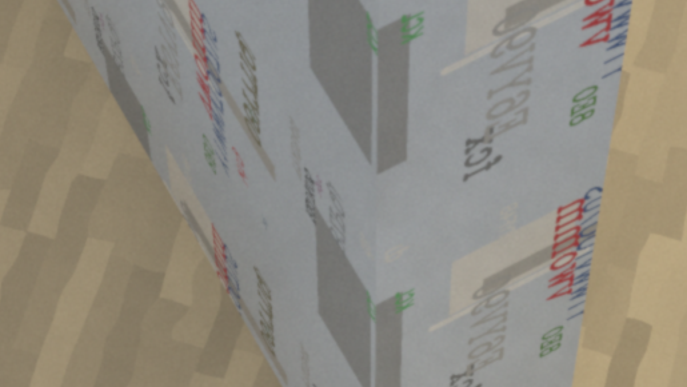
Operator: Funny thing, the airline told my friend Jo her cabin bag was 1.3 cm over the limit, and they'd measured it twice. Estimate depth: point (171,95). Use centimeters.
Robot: 77.5 cm
